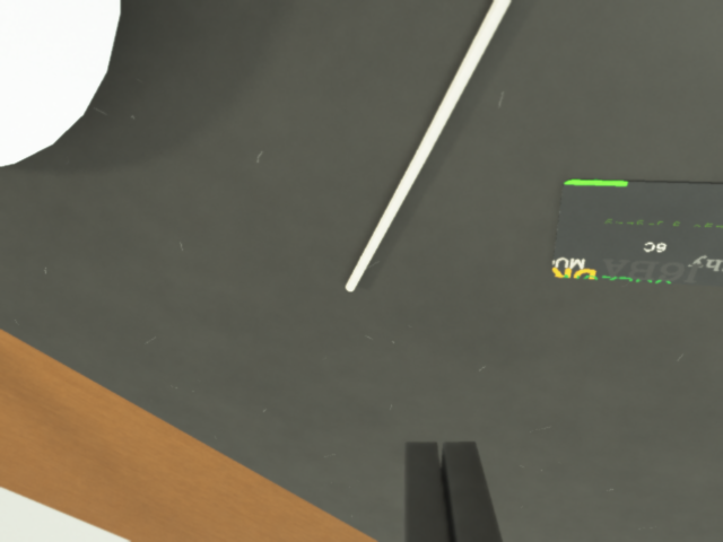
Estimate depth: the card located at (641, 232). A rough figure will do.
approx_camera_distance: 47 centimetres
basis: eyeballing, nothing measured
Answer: Roughly 24 centimetres.
